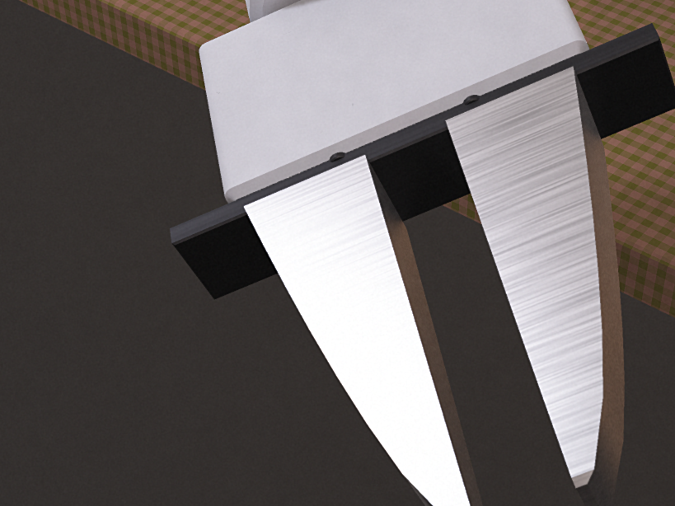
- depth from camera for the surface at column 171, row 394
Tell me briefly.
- Close to 149.3 cm.
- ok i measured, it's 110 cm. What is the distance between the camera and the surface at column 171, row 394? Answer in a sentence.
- The camera is 110 cm from the surface at column 171, row 394.
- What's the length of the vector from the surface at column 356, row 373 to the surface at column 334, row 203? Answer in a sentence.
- It comes to 3.4 cm.
